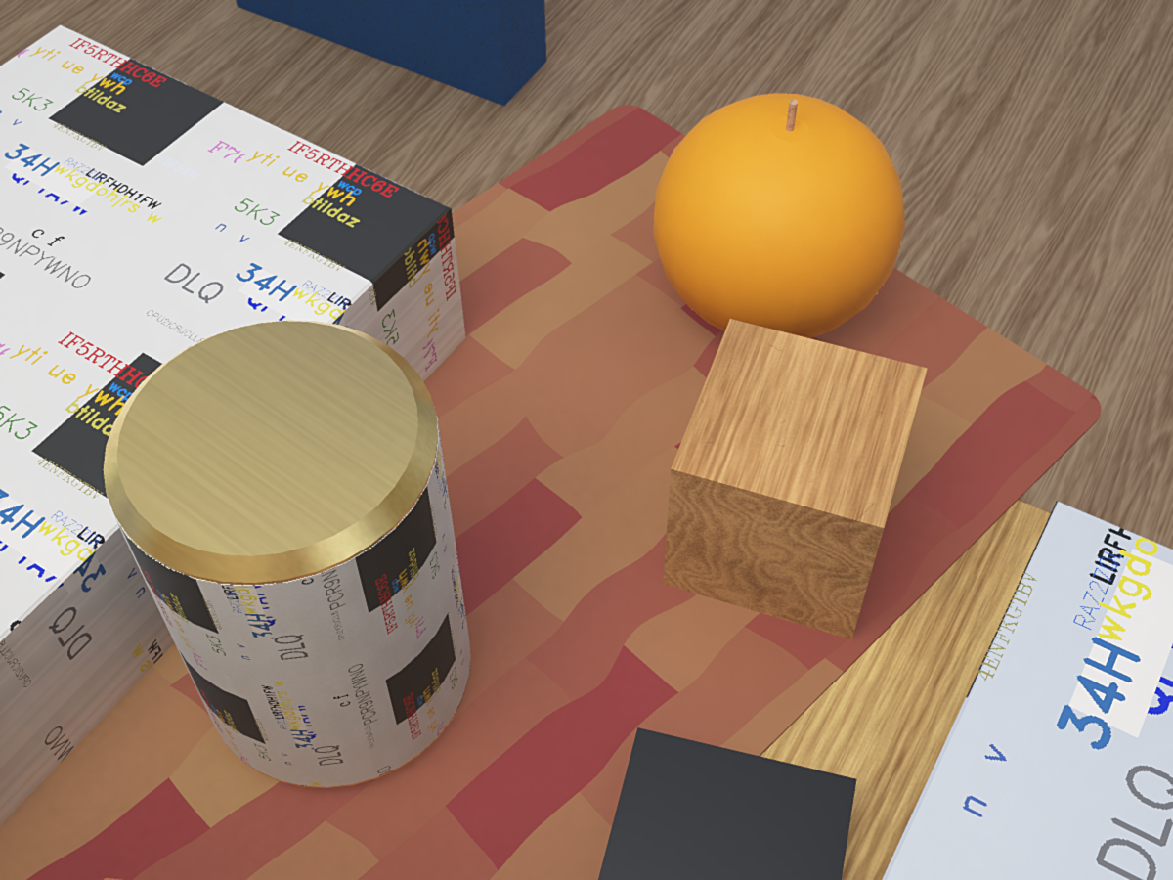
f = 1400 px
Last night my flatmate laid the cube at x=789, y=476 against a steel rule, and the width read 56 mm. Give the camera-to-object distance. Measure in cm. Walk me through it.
Real span ≈ 5.6 cm, as given
Opposite edges: (681, 444), (889, 504)
Span in the image = √((889 − 681)² + (504 − 444)²) = 216 px
Depth = focal length × real span / span in the image = 1400 × 5.6 / 216 = 36.3 cm
